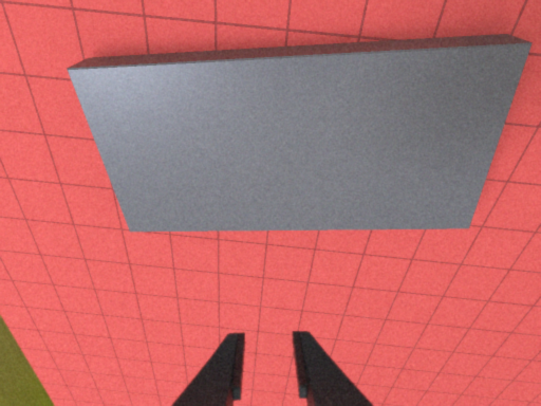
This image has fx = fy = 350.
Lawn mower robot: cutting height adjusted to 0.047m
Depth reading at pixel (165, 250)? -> It's roughly 0.283m from the lens.
